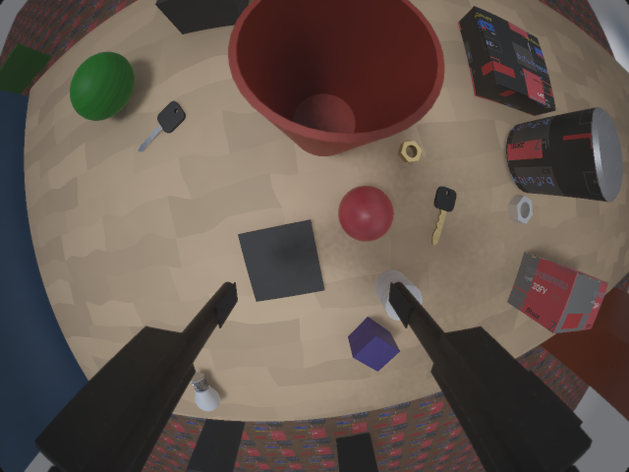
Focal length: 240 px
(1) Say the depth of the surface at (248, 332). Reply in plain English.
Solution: 20.9 centimetres.
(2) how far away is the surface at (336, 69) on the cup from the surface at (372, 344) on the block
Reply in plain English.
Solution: 20.2 centimetres
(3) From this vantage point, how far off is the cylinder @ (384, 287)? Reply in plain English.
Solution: About 17.8 centimetres from the camera.
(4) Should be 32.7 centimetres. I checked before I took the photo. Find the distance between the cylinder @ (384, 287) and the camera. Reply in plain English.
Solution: 32.7 centimetres from the camera.
